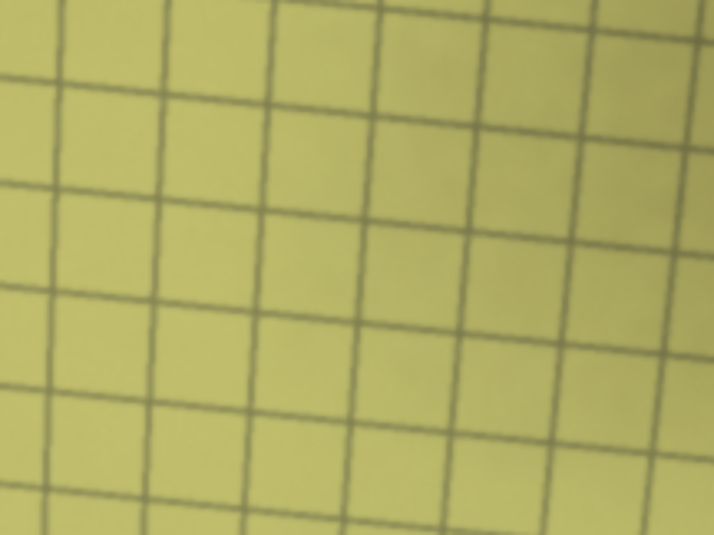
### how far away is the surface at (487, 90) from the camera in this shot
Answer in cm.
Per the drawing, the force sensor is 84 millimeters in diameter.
24.5

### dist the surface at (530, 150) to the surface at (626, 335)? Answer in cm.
3.6

